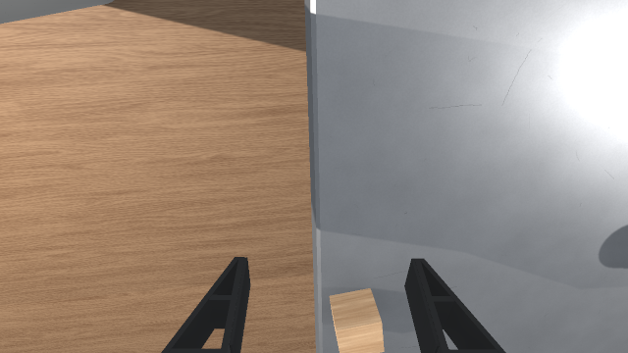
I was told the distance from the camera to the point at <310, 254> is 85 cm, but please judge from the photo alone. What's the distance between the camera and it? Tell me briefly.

Maybe 105.4 cm.

